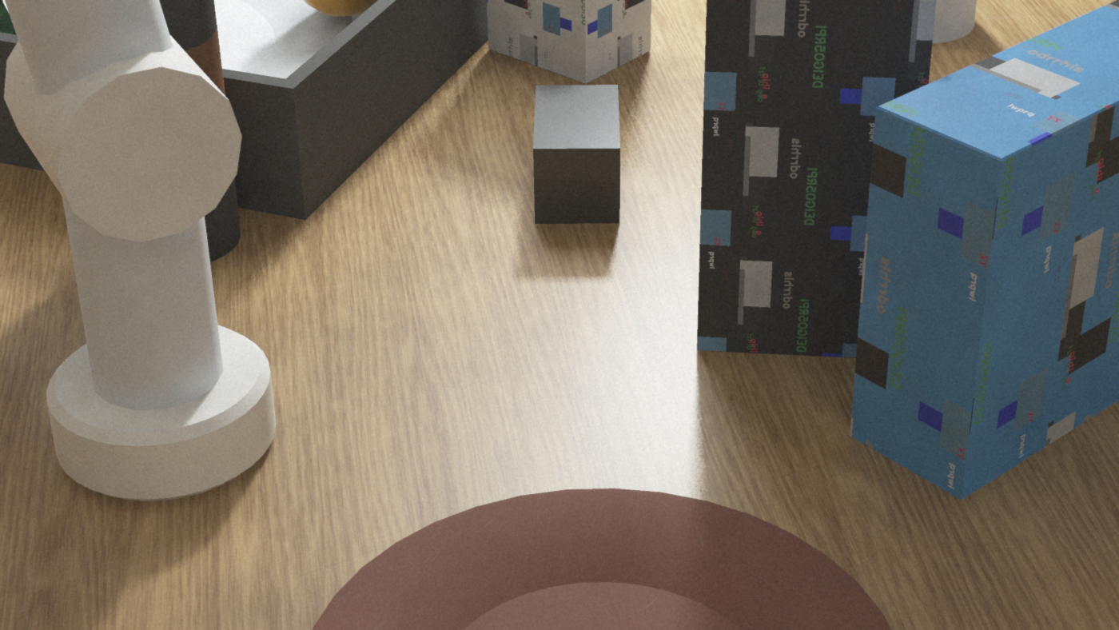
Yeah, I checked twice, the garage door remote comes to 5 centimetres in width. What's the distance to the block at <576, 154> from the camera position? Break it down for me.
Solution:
Actual size ≈ 4.4 cm
Edge pixels: (533, 154), (619, 154)
Size in the image = 619 − 533 = 86 px
Focal length ≈ 1970 px
Depth = focal length × actual size / size in the image = 1970 × 4.4 / 86 = 100.8 cm
